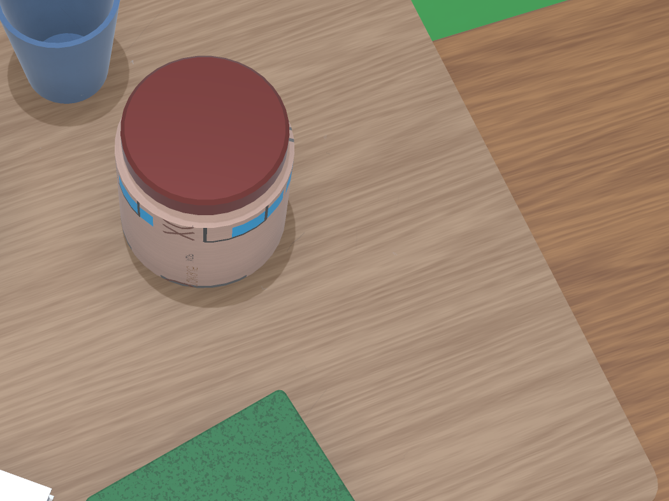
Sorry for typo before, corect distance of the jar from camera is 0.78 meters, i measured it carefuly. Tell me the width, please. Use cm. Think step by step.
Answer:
Distance = 78.0 cm (as stated)
Edges: (116, 171), (291, 171)
Apparent span = 291 - 116 = 175 px
Focal length ~ 1600 px
Physical span = distance * apparent span / focal length = 78.0 * 175 / 1600 = 8.5 cm
